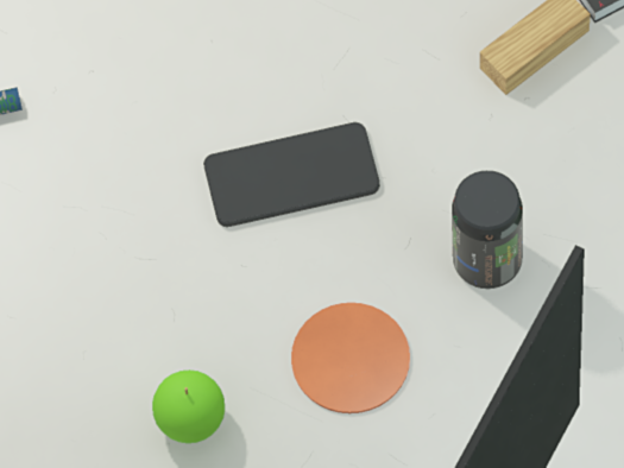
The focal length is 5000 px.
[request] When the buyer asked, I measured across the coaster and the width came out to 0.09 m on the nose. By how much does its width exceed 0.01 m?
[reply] 0.08 m
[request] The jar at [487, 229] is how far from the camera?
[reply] about 3.75 m
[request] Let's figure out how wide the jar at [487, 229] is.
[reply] about 0.05 m
